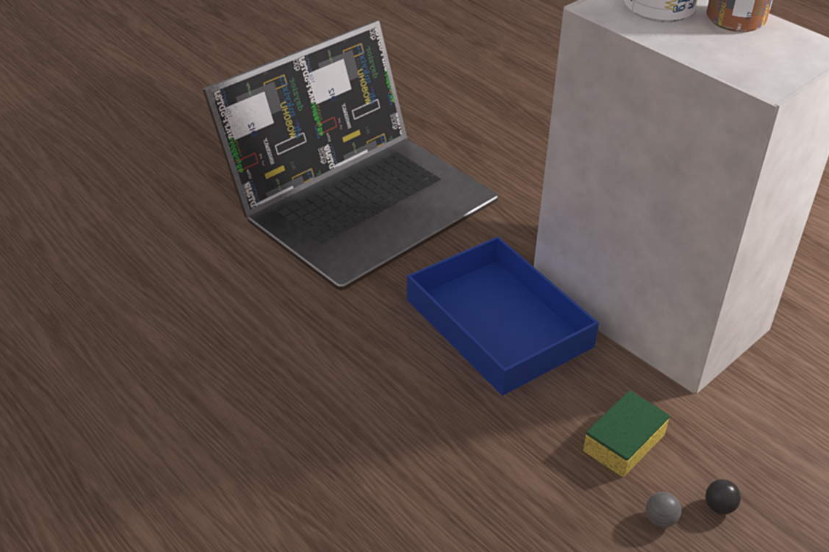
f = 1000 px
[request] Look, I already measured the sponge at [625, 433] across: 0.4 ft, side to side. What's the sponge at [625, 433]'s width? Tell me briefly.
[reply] The stated value is 0.4 ft.
